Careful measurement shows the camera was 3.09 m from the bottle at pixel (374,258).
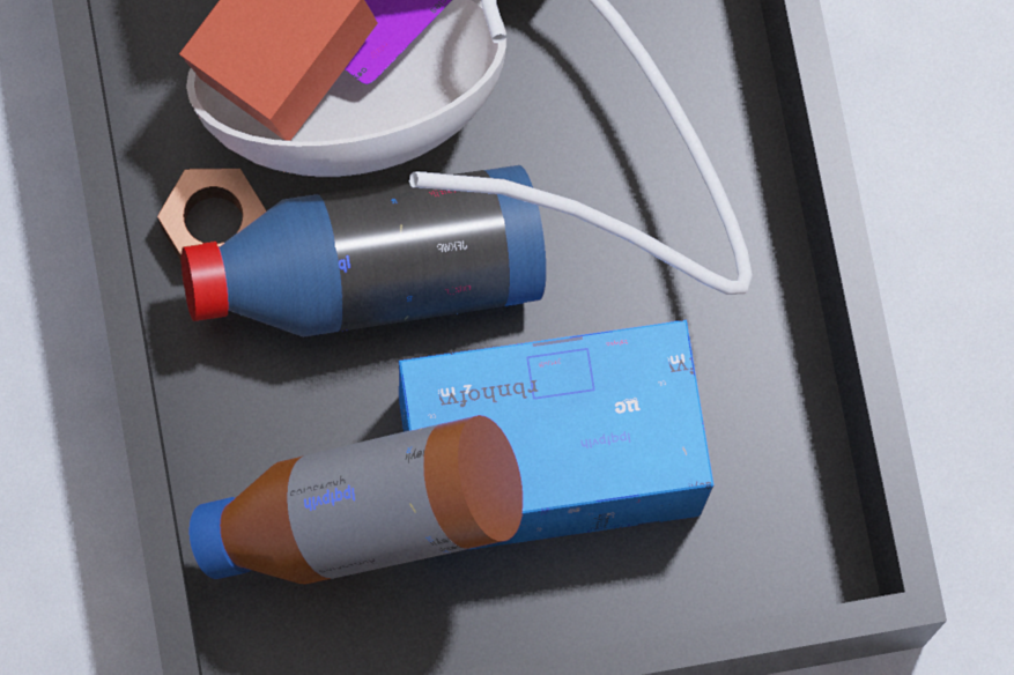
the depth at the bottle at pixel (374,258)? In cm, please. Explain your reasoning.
Depth ≈ 309.0 cm (from the question)
No estimate is needed, so the answer is 309.0 cm.
